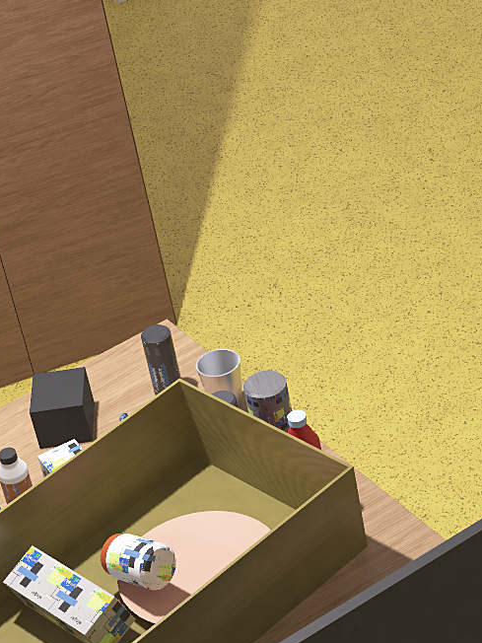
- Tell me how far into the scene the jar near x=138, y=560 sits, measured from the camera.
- Approx. 3.26 m.
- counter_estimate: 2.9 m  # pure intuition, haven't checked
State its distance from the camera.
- Approx. 3.26 m.
